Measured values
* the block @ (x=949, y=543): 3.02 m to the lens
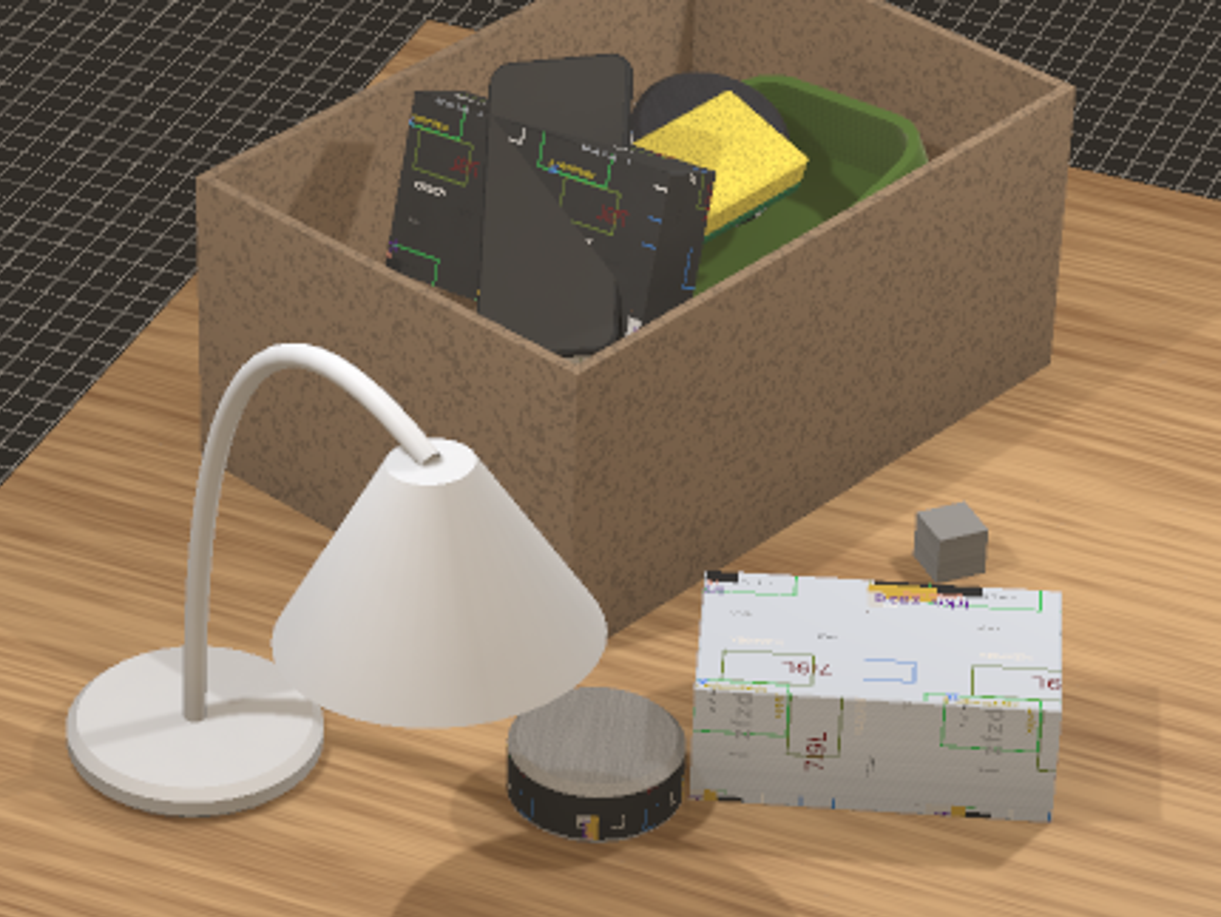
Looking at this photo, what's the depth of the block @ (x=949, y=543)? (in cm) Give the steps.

Distance from the camera = 302.0 cm (from the question)
No estimate is needed, so the answer is 302.0 cm.
